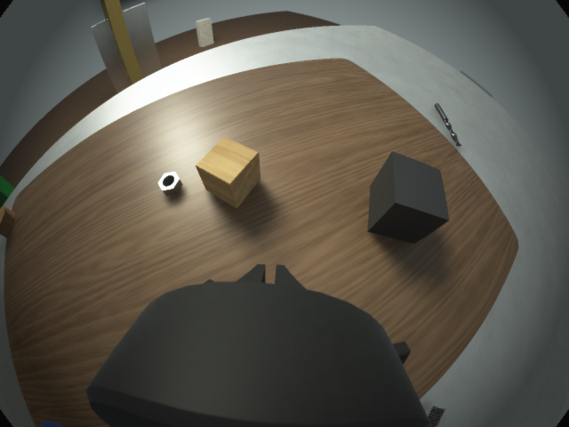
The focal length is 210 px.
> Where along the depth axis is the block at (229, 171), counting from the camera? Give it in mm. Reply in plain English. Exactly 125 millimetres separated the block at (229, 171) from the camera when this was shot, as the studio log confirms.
It's 125 millimetres away.
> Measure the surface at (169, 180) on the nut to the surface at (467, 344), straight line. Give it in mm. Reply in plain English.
It comes to 274 millimetres.
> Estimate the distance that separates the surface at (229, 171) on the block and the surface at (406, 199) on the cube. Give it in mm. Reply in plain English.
Straight line: 106 millimetres.
